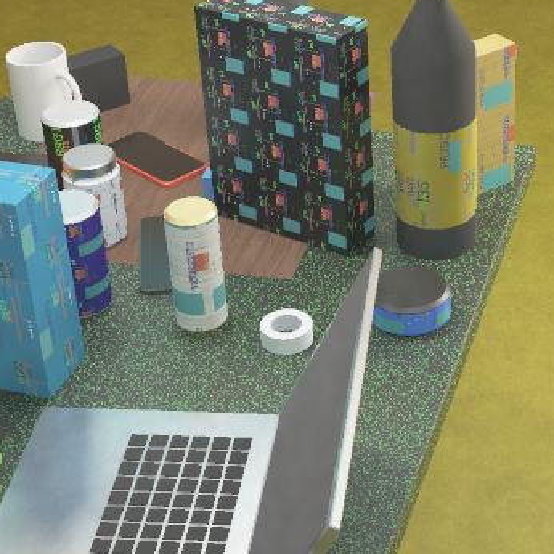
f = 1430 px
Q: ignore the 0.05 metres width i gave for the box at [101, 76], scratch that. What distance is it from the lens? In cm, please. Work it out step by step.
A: Real size ≈ 6.7 cm
Edge pixels: (78, 86), (125, 72)
Size in pixels = √((125 − 78)² + (86 − 72)²) = 49 px
Depth = focal length × real size / size in pixels = 1430 × 6.7 / 49 = 195.5 cm
